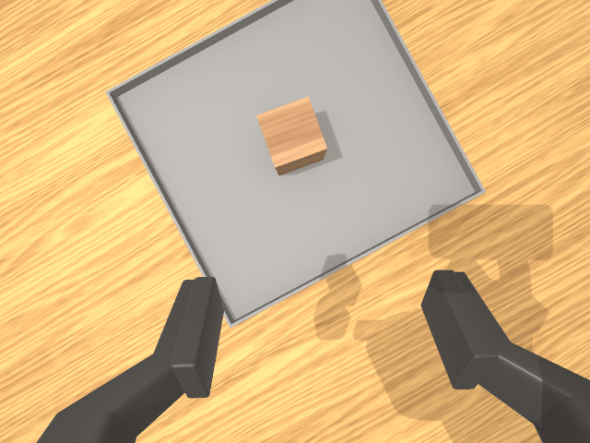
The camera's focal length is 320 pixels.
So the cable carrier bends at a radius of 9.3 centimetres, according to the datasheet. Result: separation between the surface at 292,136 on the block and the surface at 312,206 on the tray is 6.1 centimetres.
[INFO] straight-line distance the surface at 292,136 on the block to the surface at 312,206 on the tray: 6.1 centimetres
